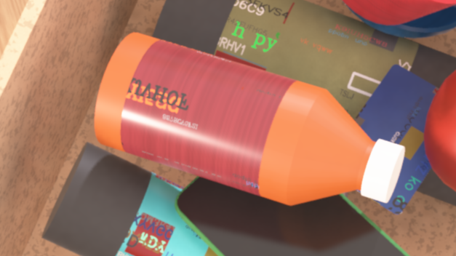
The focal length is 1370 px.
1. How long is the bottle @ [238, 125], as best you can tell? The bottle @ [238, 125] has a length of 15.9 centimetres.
15.9 centimetres
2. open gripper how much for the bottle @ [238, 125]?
6.1 centimetres
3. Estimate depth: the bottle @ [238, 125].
68.7 centimetres
